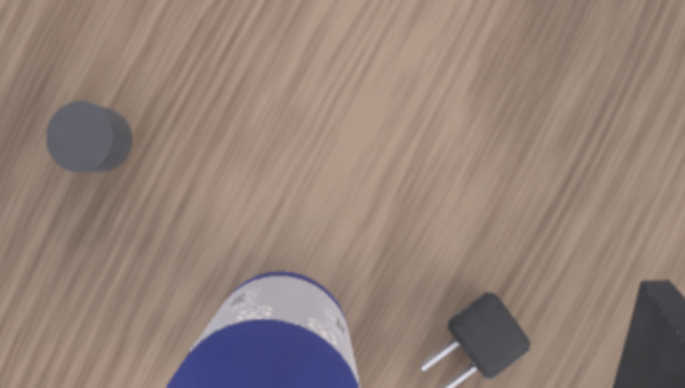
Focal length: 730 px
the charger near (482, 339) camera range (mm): 270
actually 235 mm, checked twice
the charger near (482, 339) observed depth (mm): 235
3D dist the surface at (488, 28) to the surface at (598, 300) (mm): 104
